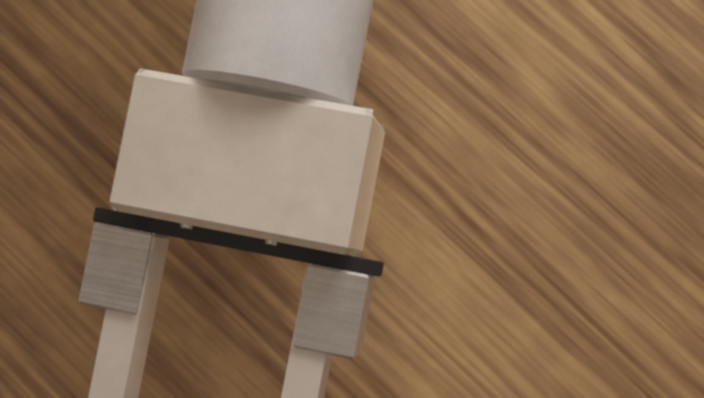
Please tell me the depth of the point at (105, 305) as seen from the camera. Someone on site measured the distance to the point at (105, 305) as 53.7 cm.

53.7 cm

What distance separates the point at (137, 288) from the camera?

53.6 cm

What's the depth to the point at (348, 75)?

53.2 cm

